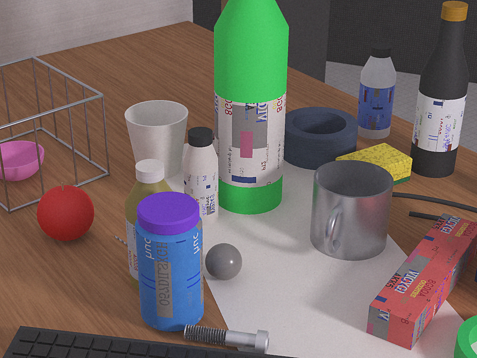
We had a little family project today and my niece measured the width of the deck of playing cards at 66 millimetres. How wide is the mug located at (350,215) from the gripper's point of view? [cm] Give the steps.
Distance ~ 89.9 cm
Opposite edges: (312, 207), (389, 213)
Size in pixels = sqrt((389 - 312)**2 + (213 - 207)**2) = 77 px
Focal length ~ 780 px
Real size = distance * size in pixels / focal length = 89.9 * 77 / 780 = 8.9 cm
